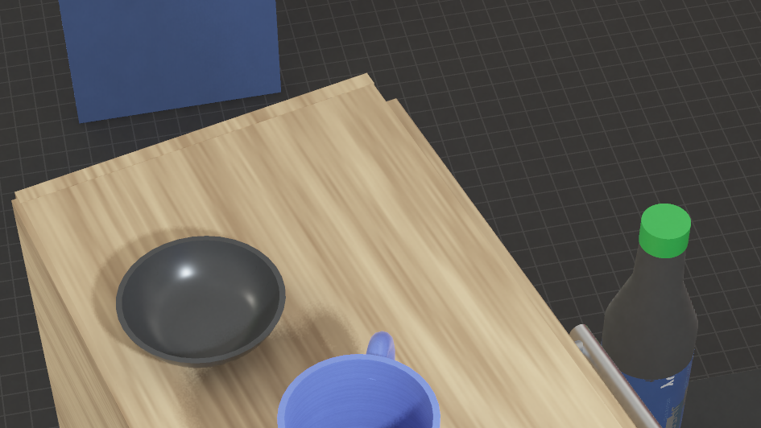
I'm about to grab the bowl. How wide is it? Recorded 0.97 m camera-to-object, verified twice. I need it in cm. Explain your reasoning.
Distance from the camera ~ 97.0 cm, as given
Endpoints: (116, 302), (284, 302)
Size in pixels = 284 - 116 = 168 px
Focal length ~ 1990 px
Real size = distance from the camera * size in pixels / focal length = 97.0 * 168 / 1990 = 8.2 cm
